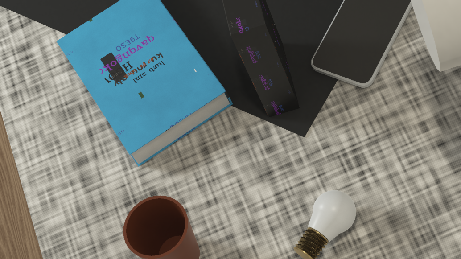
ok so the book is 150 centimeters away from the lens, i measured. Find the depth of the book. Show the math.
Depth = 150.0 cm, as given
No estimate is needed, so the answer is 150.0 cm.
